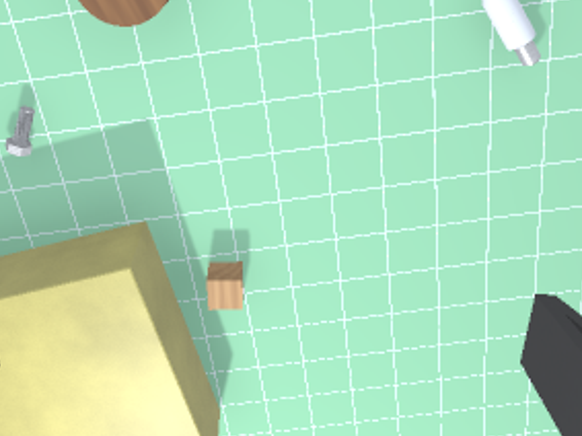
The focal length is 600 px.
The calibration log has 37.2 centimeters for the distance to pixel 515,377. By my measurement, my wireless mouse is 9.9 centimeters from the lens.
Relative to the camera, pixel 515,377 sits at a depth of 37.2 centimeters.
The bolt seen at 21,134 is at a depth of 27.4 centimeters.
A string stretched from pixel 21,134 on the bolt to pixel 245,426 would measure 22.4 centimeters.
